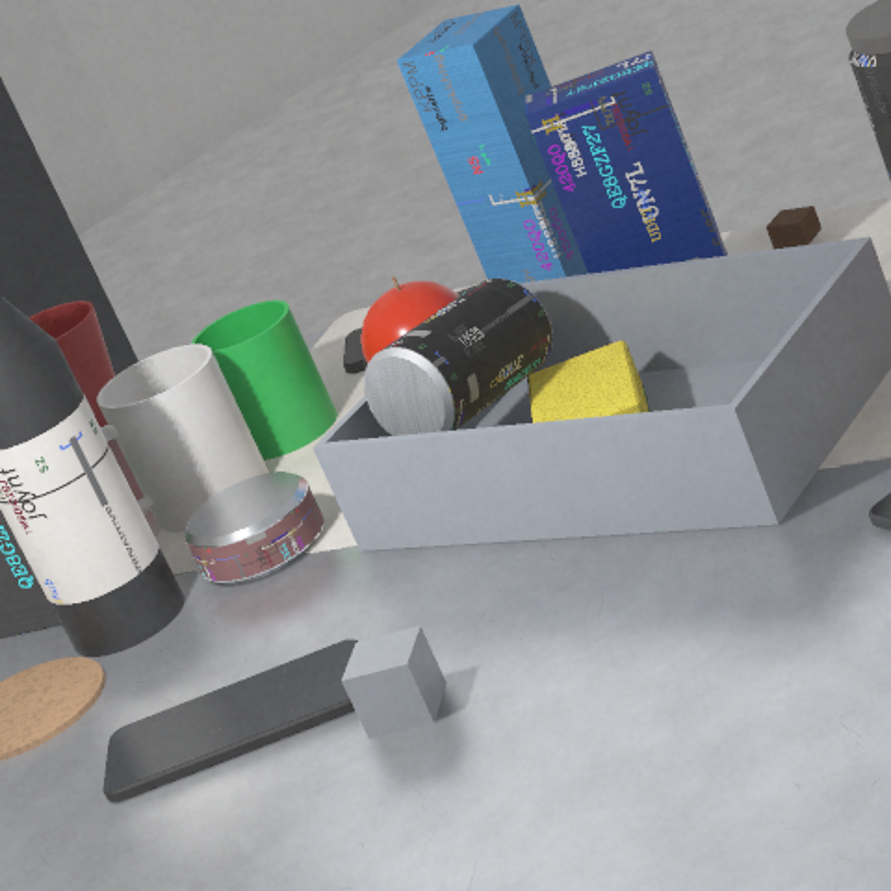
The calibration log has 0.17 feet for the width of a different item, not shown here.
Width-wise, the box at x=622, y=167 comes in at 0.3 feet.
